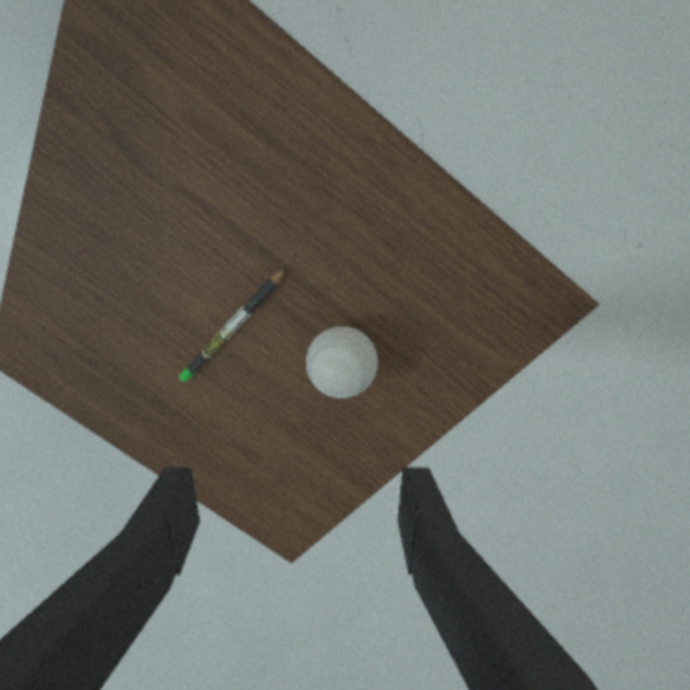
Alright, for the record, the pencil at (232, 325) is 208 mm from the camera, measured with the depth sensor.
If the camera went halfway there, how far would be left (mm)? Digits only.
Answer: 104
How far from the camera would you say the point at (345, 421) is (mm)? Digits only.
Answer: 223
